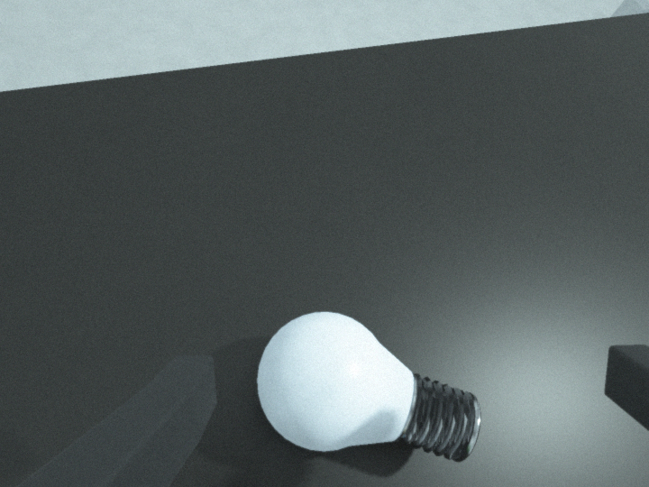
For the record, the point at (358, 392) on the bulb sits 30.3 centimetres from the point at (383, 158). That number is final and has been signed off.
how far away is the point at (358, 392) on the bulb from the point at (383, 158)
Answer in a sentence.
A straight line from the point at (358, 392) on the bulb to the point at (383, 158) would be 30.3 centimetres long.
